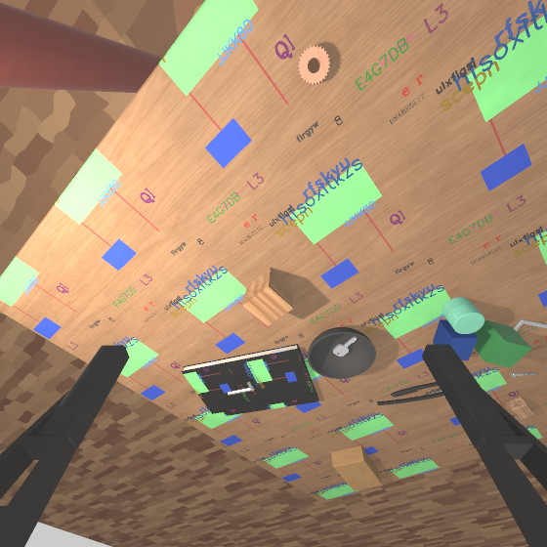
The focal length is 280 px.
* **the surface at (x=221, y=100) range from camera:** 10 inches
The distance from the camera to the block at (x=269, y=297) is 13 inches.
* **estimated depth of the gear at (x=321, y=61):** 9 inches
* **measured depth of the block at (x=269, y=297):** 13 inches
